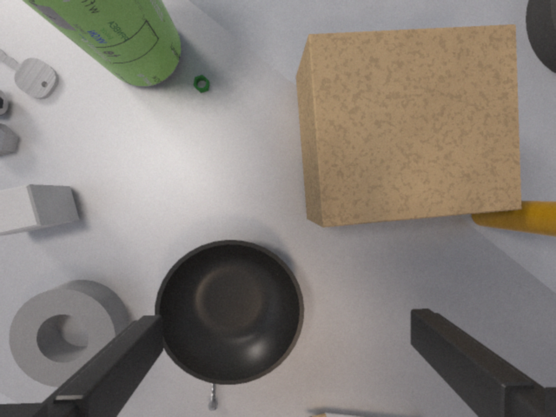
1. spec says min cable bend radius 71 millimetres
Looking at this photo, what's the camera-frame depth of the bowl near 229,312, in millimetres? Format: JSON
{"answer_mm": 196}
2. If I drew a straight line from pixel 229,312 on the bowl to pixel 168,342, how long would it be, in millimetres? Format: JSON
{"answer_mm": 43}
